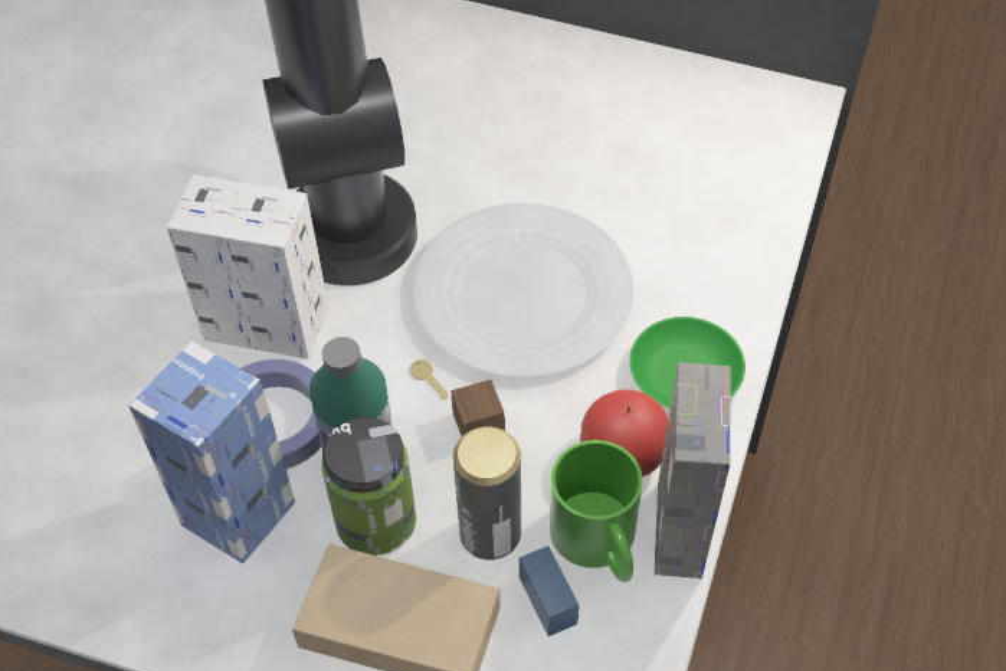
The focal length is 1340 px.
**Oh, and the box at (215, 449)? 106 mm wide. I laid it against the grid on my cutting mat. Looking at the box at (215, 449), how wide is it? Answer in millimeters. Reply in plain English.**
Edge to edge, the box at (215, 449) spans 106 mm.

